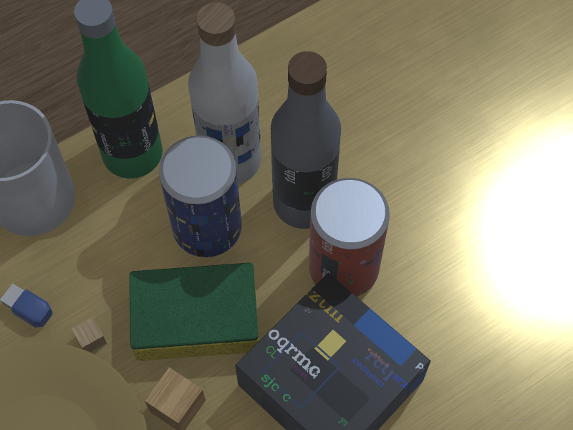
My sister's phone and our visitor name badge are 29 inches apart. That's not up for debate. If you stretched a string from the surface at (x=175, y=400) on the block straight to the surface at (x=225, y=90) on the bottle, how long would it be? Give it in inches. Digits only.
10
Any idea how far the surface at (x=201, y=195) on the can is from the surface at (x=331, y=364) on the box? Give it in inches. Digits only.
7
